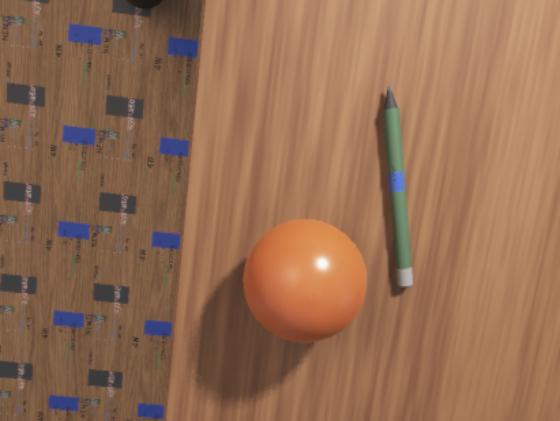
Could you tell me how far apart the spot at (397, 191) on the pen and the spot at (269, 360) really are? 12.8 cm
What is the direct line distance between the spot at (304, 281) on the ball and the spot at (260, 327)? 8.2 cm
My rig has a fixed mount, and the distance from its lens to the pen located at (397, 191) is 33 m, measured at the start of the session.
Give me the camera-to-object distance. It looks closer to 32.7 cm, so I'd double-check that 33 m.
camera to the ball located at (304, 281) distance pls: 27 cm
